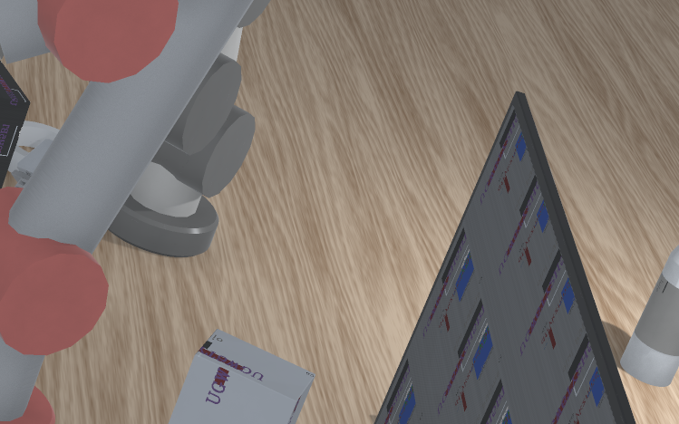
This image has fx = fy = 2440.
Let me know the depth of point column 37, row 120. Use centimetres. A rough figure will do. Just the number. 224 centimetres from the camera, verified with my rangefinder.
224
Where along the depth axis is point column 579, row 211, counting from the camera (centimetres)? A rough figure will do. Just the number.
253
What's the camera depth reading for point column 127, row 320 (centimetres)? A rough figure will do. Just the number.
195
